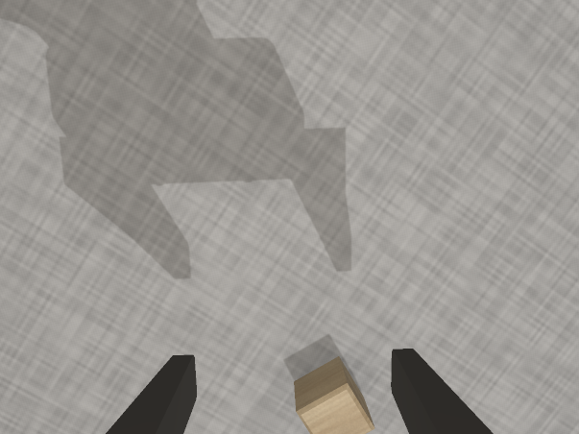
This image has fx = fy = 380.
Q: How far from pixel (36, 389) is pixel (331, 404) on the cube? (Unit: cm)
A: 13.5
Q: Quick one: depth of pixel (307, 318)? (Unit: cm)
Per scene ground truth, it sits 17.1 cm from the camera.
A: 17.1
